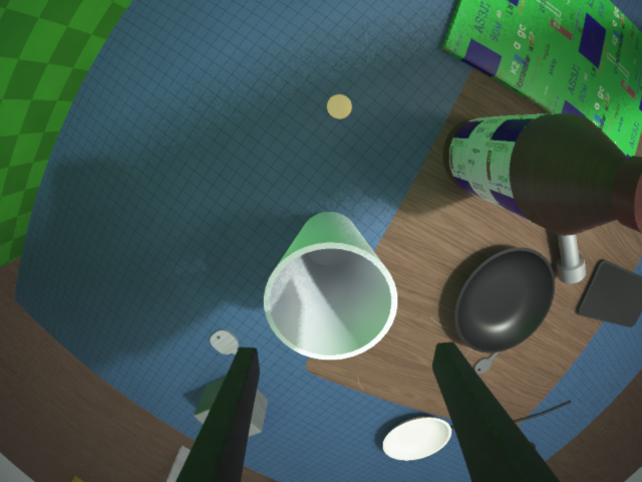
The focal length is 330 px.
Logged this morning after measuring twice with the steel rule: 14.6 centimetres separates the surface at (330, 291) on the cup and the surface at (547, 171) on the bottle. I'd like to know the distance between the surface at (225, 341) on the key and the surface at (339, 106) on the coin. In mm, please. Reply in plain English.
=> It comes to 208 millimeters.
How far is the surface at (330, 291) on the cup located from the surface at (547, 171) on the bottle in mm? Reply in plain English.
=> 146 millimeters, as you mentioned.
